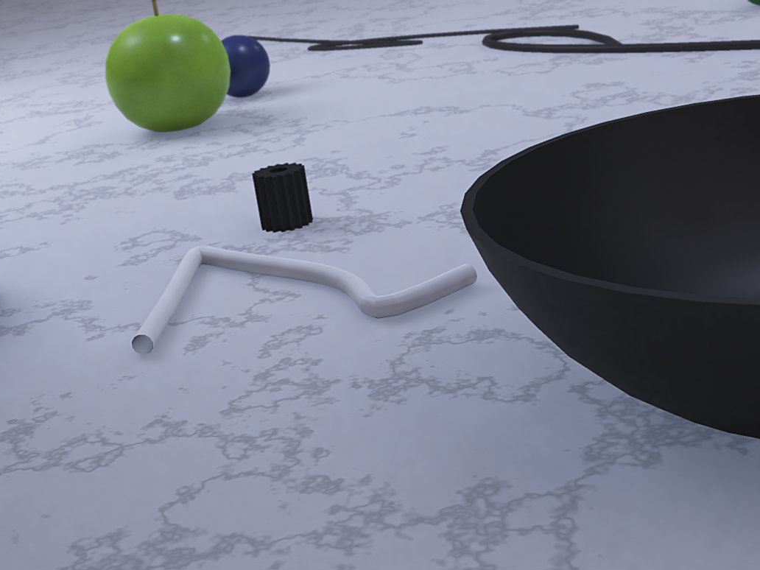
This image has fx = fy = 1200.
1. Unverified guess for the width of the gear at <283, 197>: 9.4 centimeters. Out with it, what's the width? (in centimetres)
Approx. 2.1 centimeters.
